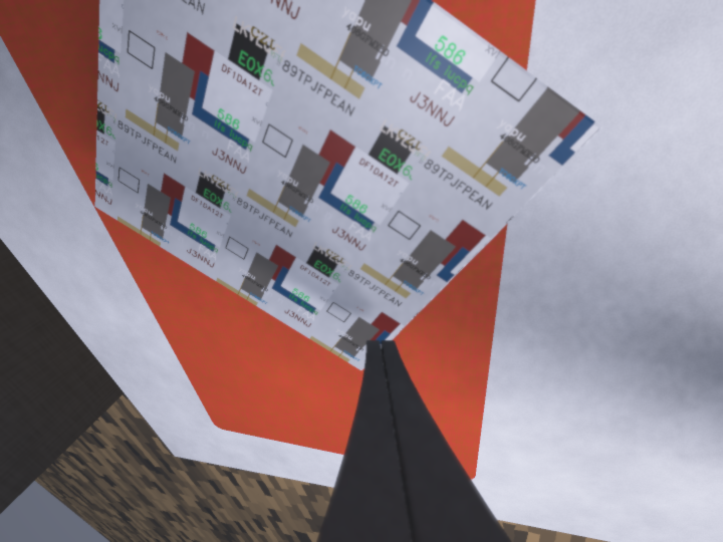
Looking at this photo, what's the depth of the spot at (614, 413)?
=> That's 0.207 m.
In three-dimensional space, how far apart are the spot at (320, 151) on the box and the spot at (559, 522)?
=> Around 0.359 m, point to point.
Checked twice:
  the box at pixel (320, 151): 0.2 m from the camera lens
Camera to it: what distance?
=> It's 0.2 m away.
